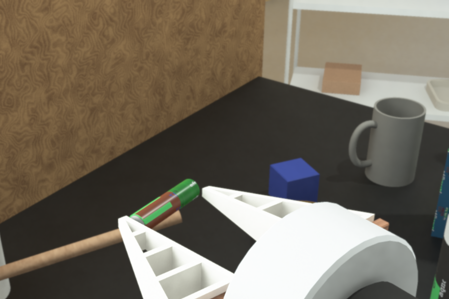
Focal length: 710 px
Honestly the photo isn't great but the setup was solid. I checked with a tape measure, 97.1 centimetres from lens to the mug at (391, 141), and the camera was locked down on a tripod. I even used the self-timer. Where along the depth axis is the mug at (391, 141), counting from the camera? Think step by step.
Distance = 97.1 cm, as given
There's nothing to calculate: the depth is 97.1 cm.
